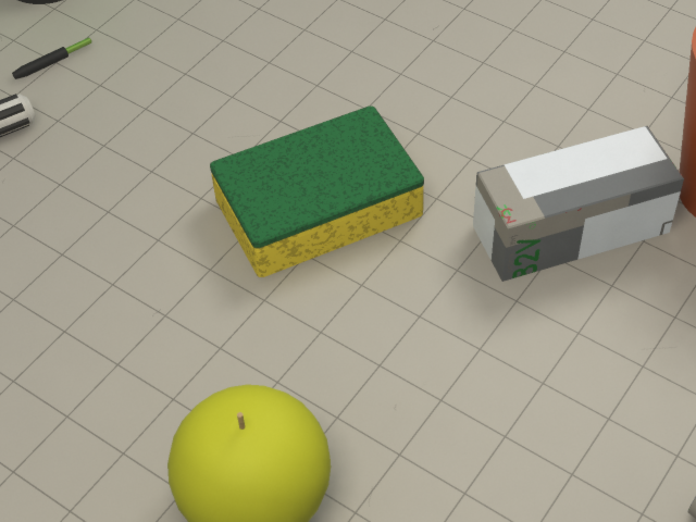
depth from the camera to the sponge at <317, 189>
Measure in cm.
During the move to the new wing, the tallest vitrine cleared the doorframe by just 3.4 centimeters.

About 65.9 centimeters from the camera.

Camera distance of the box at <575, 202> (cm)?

About 62.9 centimeters from the camera.

